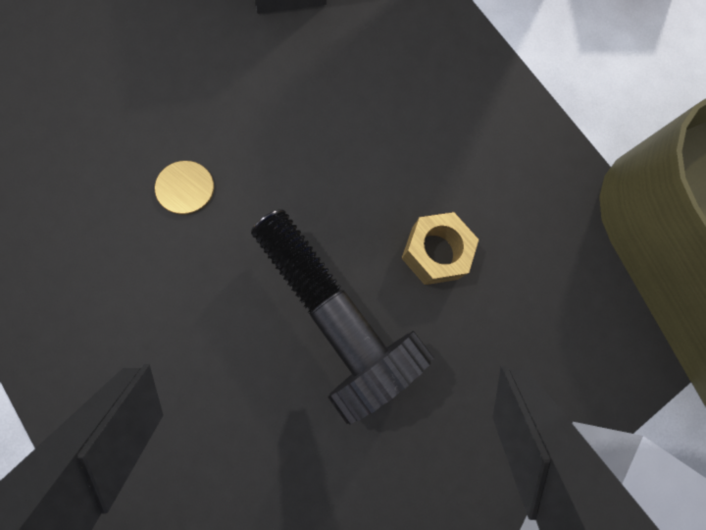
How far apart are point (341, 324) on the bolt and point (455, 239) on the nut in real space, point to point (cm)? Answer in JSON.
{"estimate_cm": 6.5}
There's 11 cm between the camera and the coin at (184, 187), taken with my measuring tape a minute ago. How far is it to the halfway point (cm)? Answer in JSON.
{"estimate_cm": 5.5}
